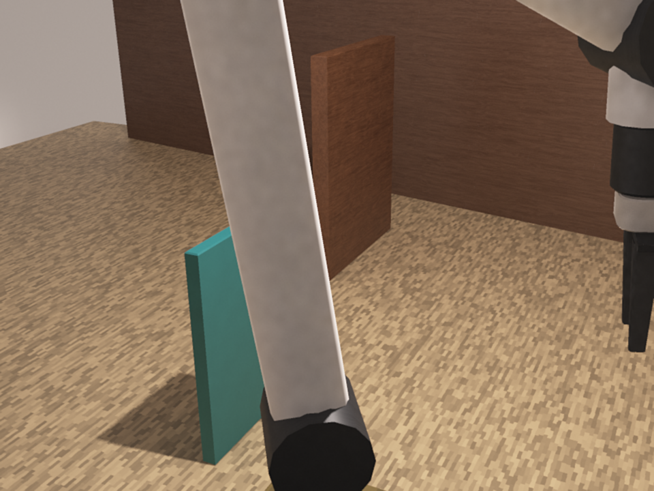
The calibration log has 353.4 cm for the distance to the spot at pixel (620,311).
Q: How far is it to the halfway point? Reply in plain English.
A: Going by the figure you gave, it's 176.7 cm.
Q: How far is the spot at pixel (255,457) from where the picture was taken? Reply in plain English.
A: 257.5 cm.
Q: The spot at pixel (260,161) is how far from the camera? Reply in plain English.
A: The depth is 58.5 cm.
